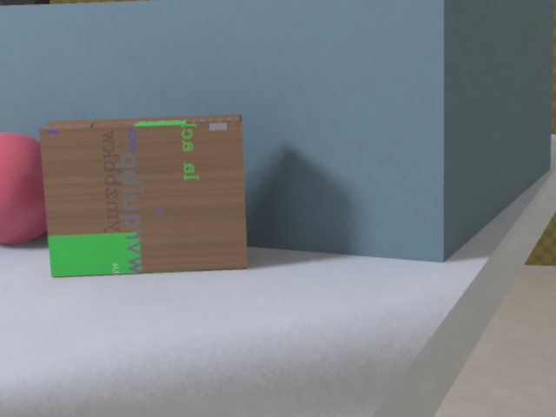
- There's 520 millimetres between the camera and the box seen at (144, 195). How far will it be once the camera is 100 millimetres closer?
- 420 millimetres
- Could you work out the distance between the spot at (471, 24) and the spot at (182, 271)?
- 211 millimetres
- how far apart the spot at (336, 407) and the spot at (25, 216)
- 295 millimetres
